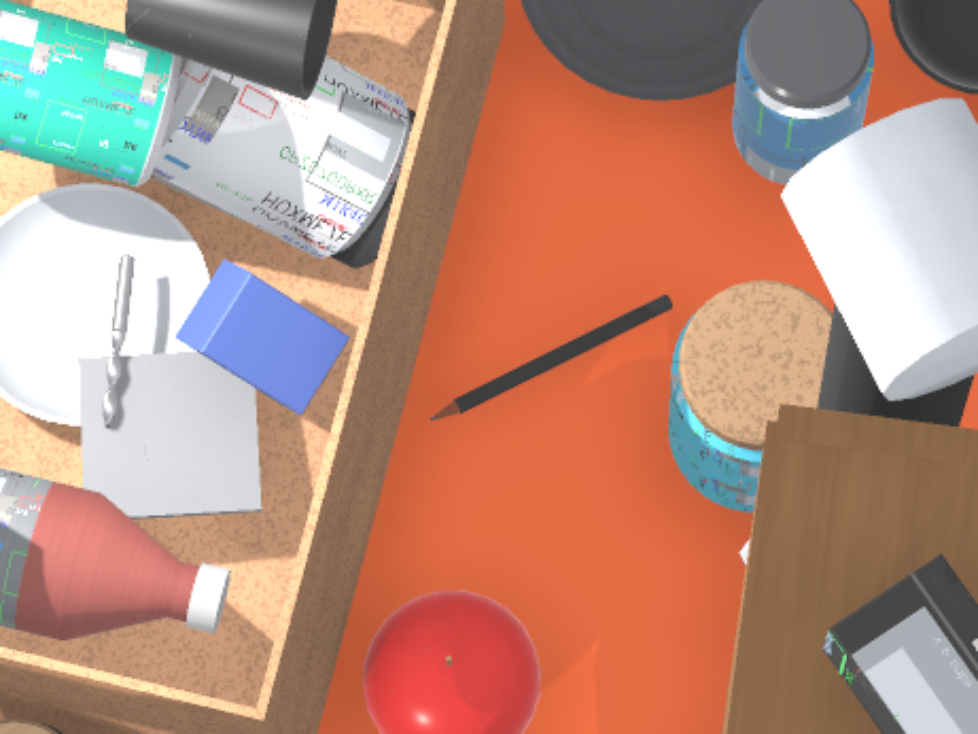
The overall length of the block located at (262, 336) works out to 0.07 m.
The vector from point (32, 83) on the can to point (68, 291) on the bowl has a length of 0.19 m.
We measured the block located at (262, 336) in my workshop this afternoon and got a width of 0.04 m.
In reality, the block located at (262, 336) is 0.04 m wide.
